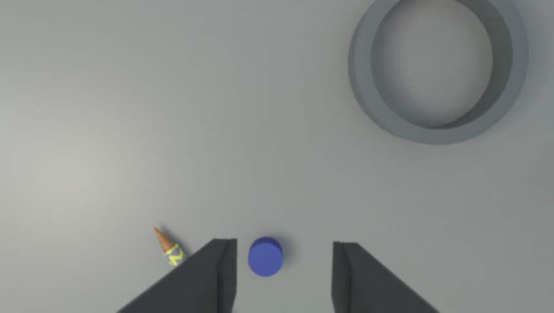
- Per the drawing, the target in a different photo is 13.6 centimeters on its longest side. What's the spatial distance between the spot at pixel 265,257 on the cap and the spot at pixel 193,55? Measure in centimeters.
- The spot at pixel 265,257 on the cap and the spot at pixel 193,55 are 12.5 centimeters apart.
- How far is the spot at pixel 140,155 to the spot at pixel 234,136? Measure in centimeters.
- The straight-line distance between the spot at pixel 140,155 and the spot at pixel 234,136 is 5.8 centimeters.
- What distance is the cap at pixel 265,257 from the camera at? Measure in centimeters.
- Relative to the camera, the cap at pixel 265,257 sits at a depth of 27.6 centimeters.
